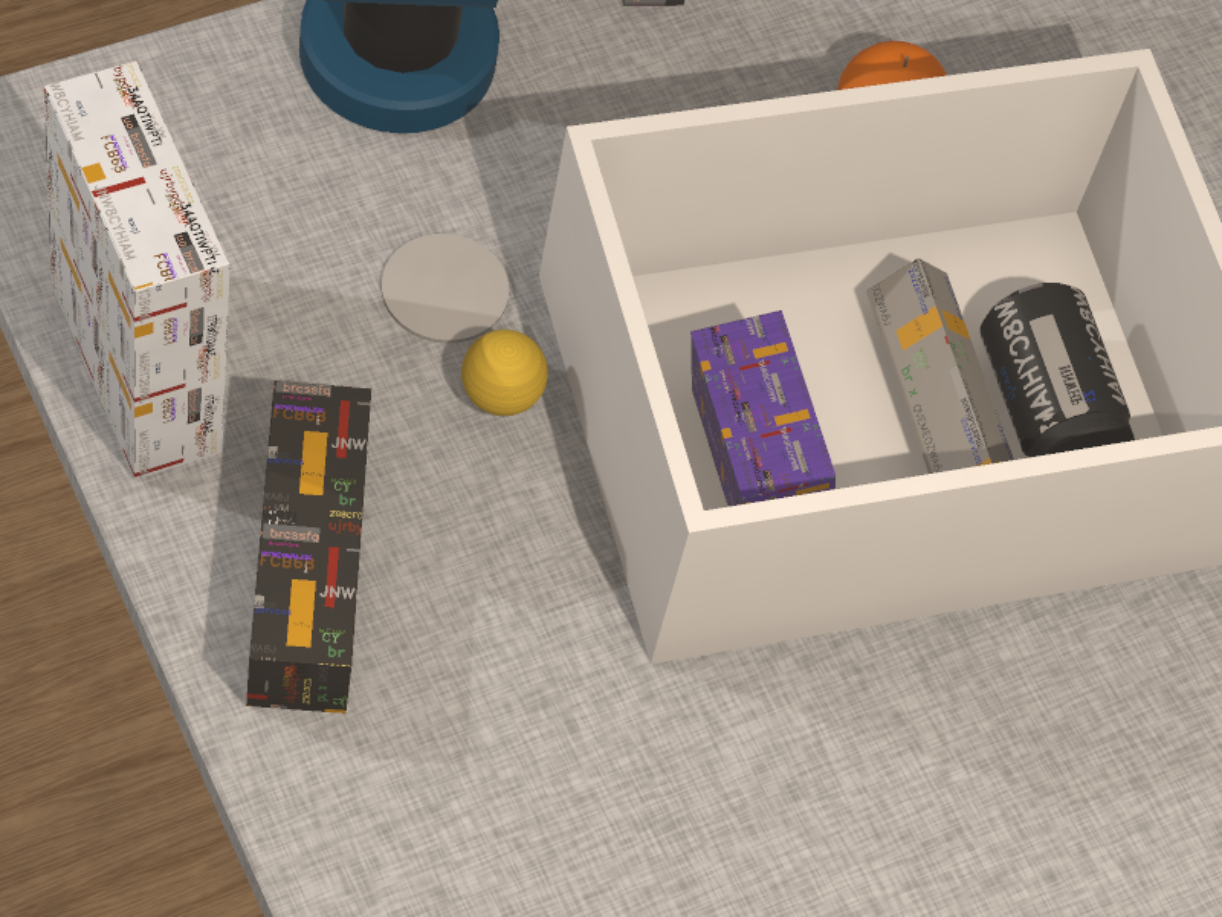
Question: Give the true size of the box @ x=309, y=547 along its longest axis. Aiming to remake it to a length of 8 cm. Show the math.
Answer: Distance from the camera: about 205.1 cm
Endpoints: (296, 710), (324, 385)
Size in the image = sqrt((324 - 296)^2 + (710 - 385)^2) = 326 px
Focal length: about 3280 px
Actual size = distance from the camera * size in the image / focal length = 205.1 * 326 / 3280 = 20.4 cm
